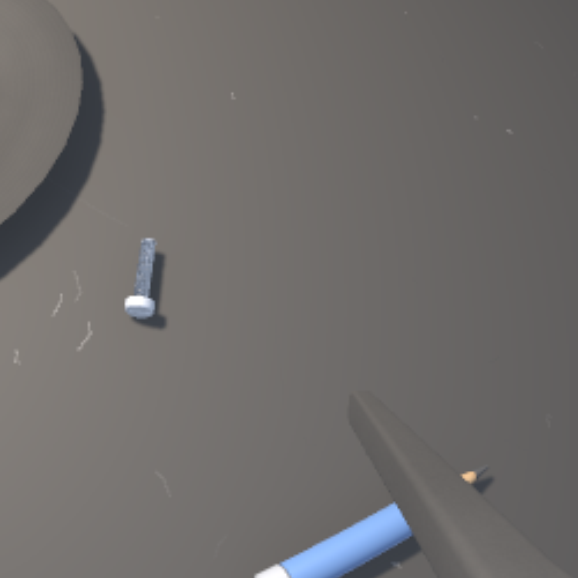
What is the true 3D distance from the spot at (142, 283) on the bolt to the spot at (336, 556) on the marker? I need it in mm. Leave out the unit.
124
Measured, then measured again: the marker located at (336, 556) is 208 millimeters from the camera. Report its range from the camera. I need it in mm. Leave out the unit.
208
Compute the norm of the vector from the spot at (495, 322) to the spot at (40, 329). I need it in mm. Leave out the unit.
194
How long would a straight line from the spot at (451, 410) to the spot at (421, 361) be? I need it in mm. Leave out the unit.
24
